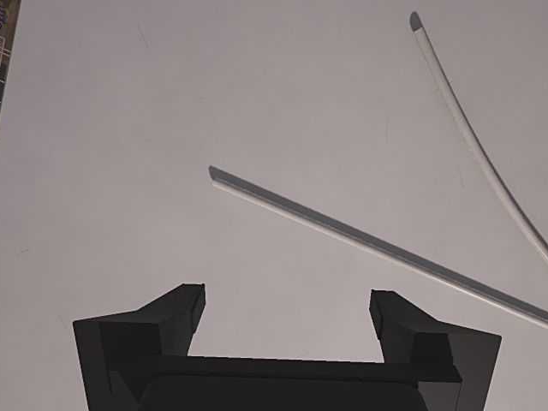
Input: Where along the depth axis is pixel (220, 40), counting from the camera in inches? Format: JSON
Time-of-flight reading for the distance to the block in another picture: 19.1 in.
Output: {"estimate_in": 8.9}
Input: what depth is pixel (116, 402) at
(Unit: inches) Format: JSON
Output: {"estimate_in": 4}
